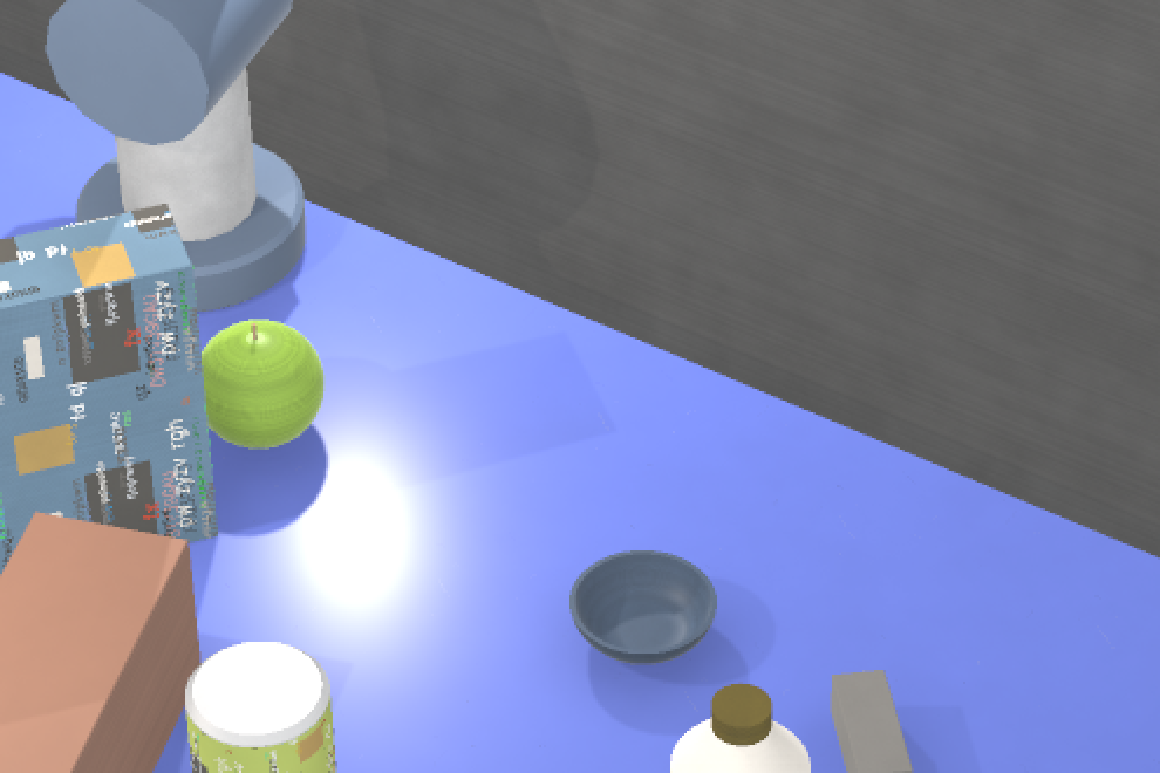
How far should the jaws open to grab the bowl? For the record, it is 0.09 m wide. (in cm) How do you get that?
Actual size = 9.0 cm (your figure)
There's nothing to calculate: the width is 9.0 cm.
